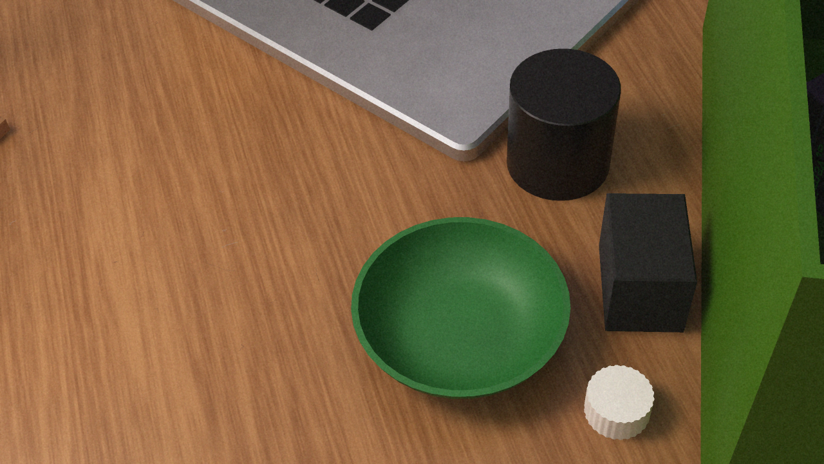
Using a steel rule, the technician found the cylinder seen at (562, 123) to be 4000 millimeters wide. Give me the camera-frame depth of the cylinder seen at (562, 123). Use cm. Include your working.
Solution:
4000 millimeters can't be right, so I'll go by the picture.
Physical size ≈ 4.9 cm
Edges: (509, 120), (615, 128)
Size in the image = √((615 − 509)² + (128 − 120)²) = 106 px
Focal length ≈ 1120 px
Depth = focal length × physical size / size in the image = 1120 × 4.9 / 106 = 51.8 cm
